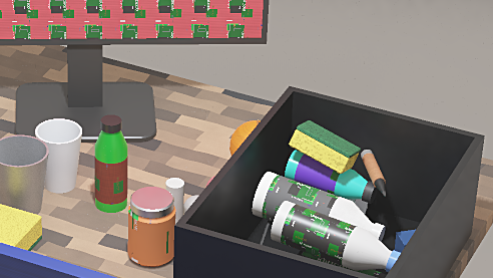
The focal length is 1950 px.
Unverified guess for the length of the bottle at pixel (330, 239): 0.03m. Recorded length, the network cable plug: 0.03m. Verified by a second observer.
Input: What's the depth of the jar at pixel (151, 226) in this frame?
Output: 2.73m
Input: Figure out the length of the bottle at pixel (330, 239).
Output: 0.17m
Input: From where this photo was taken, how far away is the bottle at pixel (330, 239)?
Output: 2.6m
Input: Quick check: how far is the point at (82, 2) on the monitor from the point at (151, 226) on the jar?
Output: 0.44m
